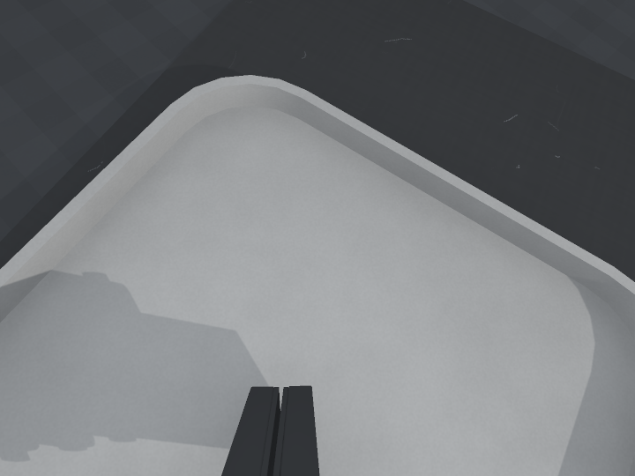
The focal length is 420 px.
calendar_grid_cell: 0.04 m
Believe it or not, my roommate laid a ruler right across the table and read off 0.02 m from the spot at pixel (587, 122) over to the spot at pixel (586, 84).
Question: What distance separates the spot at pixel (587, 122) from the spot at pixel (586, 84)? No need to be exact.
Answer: 0.02 m

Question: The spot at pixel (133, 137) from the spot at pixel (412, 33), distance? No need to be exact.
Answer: 0.12 m

